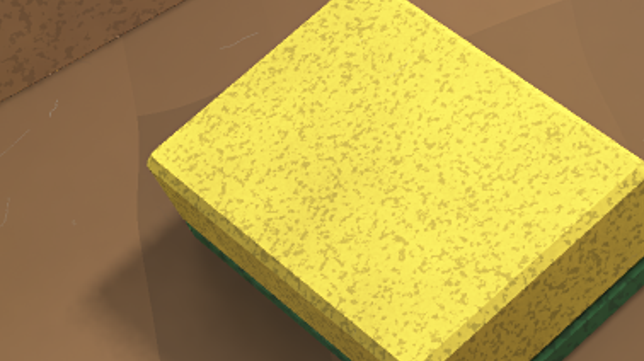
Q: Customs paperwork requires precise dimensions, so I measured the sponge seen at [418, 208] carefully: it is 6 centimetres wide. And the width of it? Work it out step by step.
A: Physical span ≈ 6.0 cm (your figure)
There's nothing to calculate: the width is 6.0 cm.
